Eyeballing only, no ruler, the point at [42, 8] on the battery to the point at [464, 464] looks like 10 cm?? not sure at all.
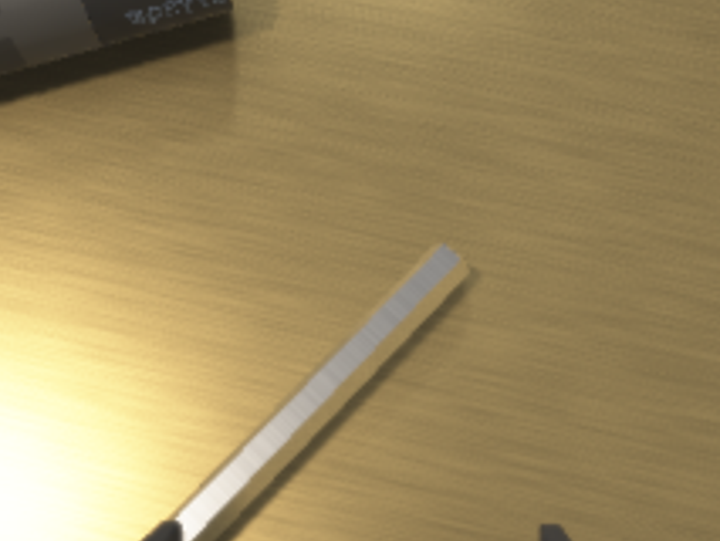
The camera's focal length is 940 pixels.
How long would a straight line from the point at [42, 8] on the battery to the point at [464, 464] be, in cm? My estimate is 11 cm.
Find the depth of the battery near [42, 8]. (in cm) I'd estimate 17.2 cm.
